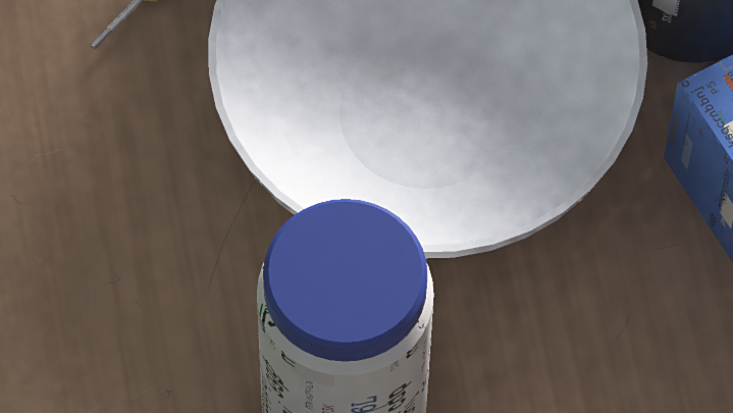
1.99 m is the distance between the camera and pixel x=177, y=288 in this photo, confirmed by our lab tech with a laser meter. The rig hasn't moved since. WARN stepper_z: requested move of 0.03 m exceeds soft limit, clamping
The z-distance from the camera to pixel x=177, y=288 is 1.99 m.
